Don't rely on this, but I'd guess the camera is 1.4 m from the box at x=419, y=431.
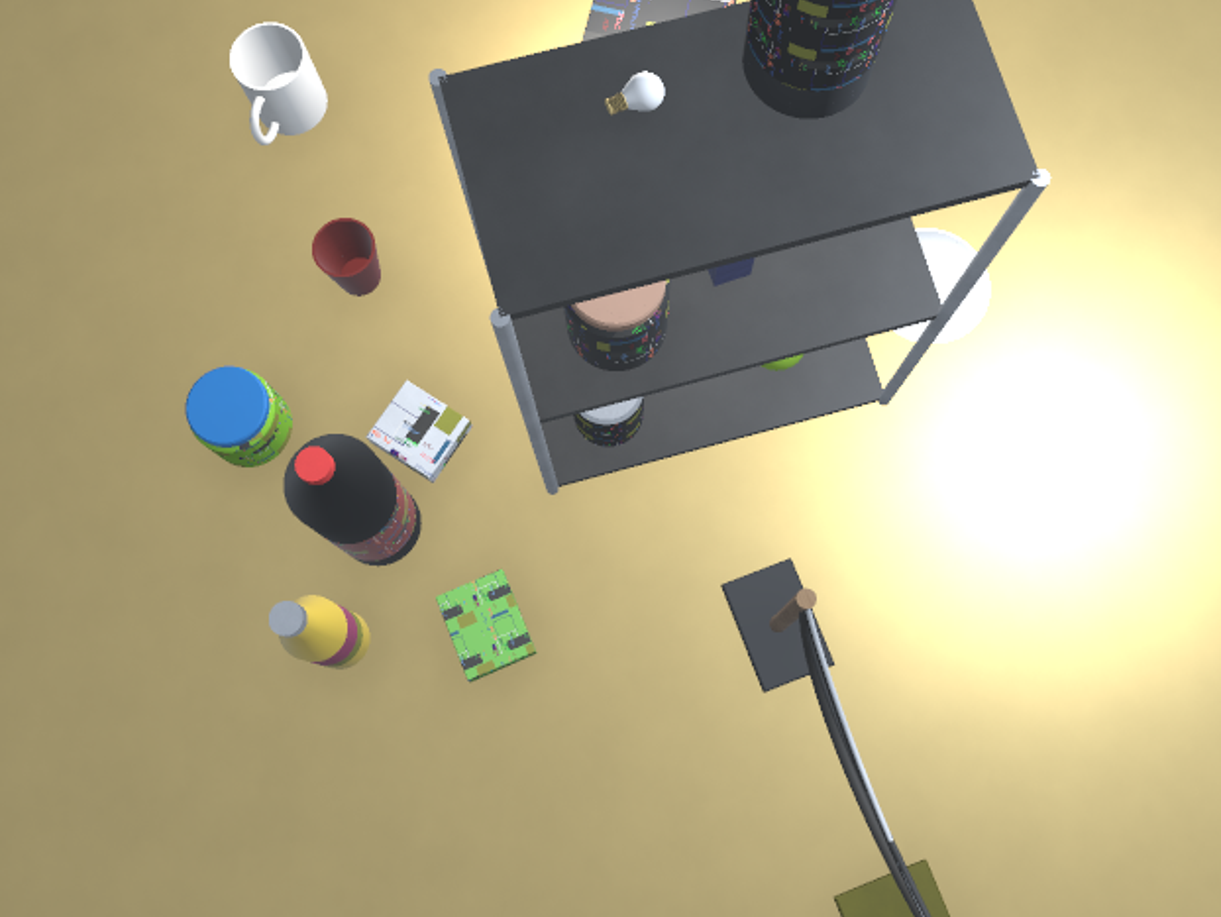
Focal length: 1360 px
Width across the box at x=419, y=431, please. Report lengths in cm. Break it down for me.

Distance: about 143.1 cm
Edge pixels: (387, 409), (452, 453)
Span in pixels = sqrt((452 - 387)^2 + (453 - 409)^2) = 78 px
Actual span = distance * span in pixels / focal length = 143.1 * 78 / 1360 = 8.2 cm
